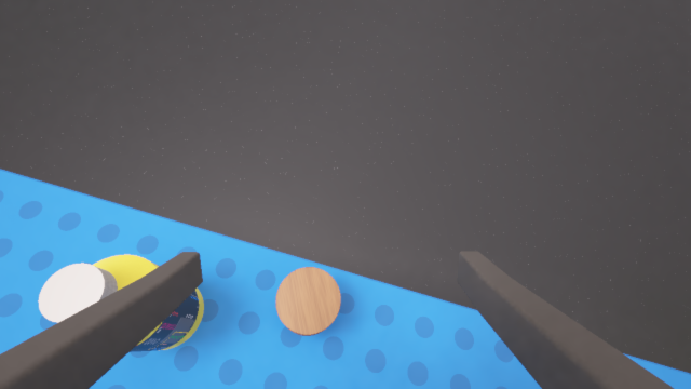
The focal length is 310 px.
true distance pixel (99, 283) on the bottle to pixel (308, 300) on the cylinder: 13.6 cm
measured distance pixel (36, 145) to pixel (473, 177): 161.2 cm
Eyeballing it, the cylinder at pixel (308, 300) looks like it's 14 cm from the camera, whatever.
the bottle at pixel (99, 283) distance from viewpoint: 16.6 cm
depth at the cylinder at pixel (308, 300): 24.7 cm
